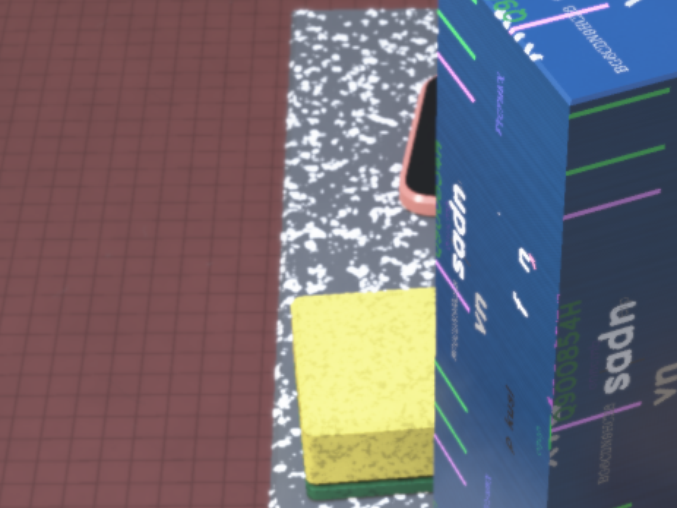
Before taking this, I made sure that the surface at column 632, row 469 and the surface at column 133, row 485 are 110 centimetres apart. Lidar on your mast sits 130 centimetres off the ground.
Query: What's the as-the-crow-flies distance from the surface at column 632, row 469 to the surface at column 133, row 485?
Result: 110 centimetres
